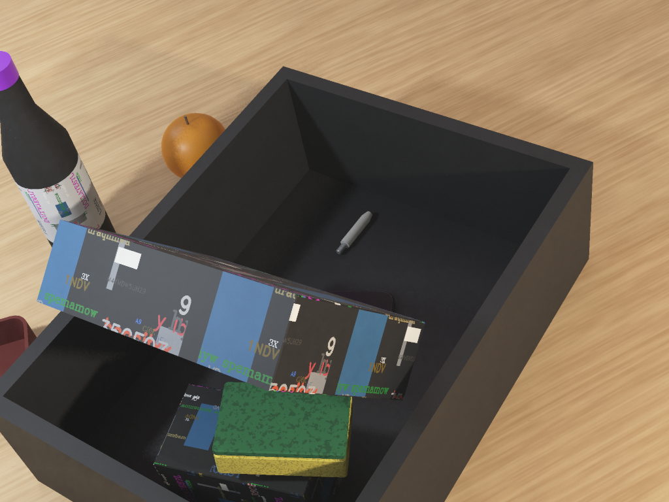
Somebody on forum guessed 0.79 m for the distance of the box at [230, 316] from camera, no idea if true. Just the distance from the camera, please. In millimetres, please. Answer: 623
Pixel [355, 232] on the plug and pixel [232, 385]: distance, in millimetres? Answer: 257
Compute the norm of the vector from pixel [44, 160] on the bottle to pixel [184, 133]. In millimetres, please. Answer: 159
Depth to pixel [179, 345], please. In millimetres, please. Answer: 640
